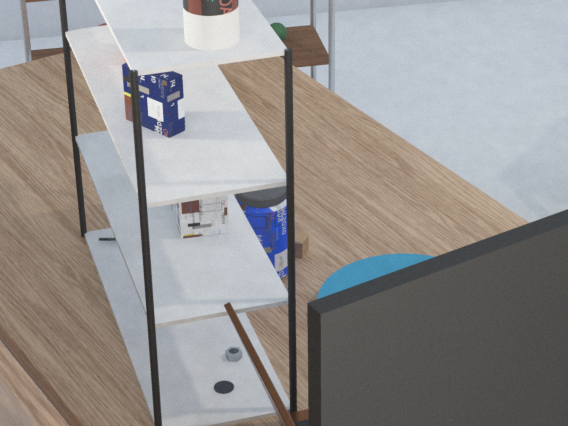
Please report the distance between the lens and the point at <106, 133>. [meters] 2.21
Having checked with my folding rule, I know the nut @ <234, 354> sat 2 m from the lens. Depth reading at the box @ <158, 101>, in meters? 1.83
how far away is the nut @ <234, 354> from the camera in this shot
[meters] 2
